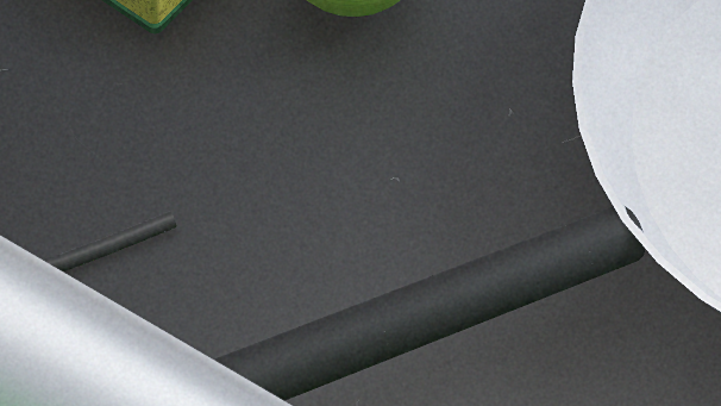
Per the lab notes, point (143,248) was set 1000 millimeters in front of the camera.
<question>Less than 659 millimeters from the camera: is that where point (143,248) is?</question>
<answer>No</answer>
